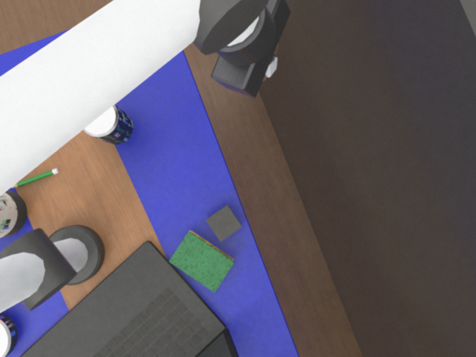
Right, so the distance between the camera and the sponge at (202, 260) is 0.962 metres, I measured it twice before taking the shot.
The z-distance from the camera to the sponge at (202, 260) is 0.962 metres.
